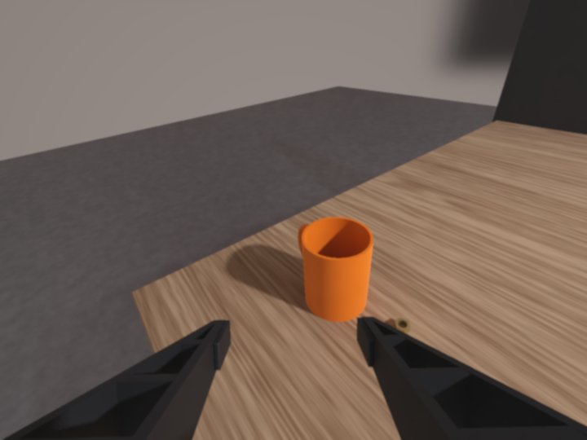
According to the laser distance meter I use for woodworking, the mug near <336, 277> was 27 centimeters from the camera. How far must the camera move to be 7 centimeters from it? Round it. 20 centimeters
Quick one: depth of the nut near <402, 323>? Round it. 30 centimeters
